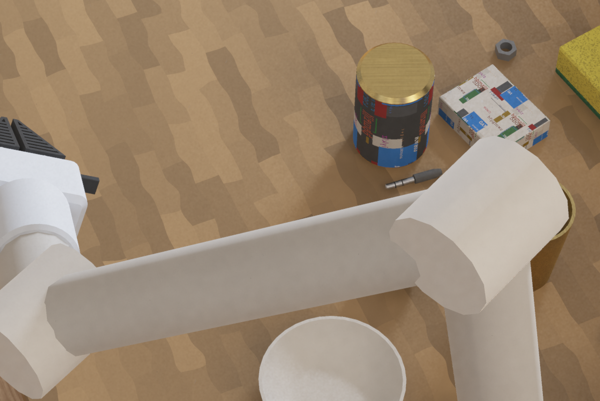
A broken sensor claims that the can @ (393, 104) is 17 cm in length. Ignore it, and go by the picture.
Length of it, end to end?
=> 13 cm
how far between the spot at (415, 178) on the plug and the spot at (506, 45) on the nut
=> 20 cm
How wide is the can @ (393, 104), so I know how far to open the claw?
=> 7 cm
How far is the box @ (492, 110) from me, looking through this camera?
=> 202 cm
